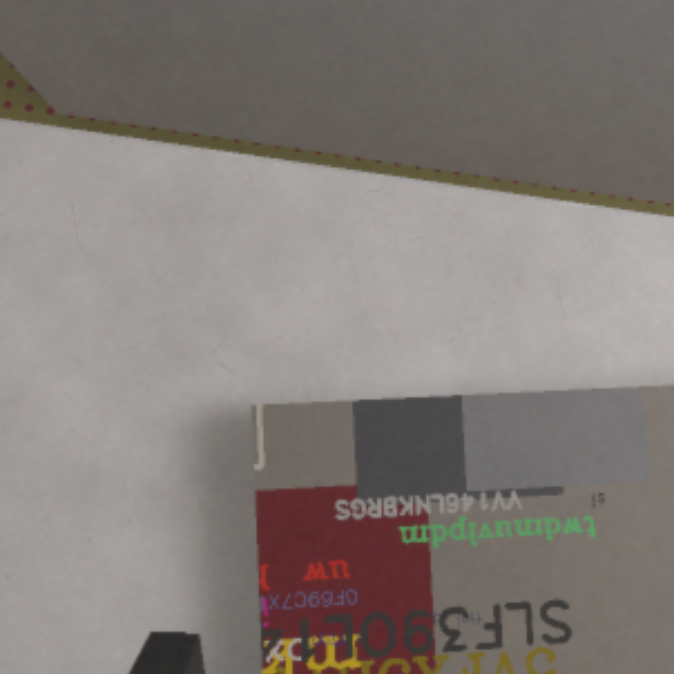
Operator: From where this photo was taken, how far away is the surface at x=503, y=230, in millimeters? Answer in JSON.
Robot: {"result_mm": 238}
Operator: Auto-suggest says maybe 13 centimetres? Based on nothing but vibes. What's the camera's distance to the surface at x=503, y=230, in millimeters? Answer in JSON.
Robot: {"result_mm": 238}
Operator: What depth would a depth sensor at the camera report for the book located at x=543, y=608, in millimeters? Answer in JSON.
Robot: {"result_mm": 211}
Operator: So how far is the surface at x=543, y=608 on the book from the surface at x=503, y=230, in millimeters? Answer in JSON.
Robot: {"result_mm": 122}
